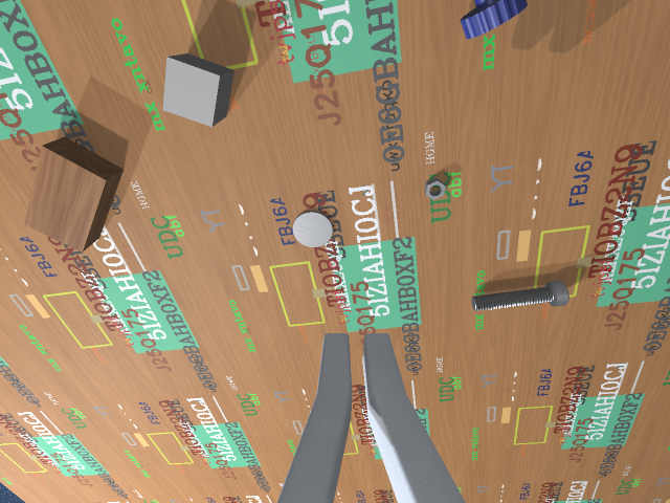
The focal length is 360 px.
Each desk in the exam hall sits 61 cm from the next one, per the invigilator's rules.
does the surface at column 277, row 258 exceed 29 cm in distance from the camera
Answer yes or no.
no

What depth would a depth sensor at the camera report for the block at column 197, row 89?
~16 cm

